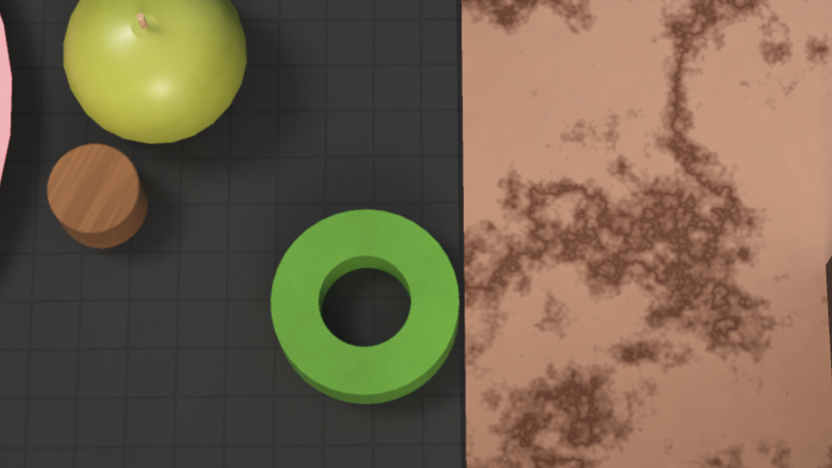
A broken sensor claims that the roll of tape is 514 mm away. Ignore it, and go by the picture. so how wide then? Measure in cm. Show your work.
Distance ≈ 81.4 cm
Opposite edges: (272, 306), (458, 306)
Apparent size = 458 - 272 = 186 px
Focal length ≈ 2370 px
Real size = distance * apparent size / focal length = 81.4 * 186 / 2370 = 6.4 cm
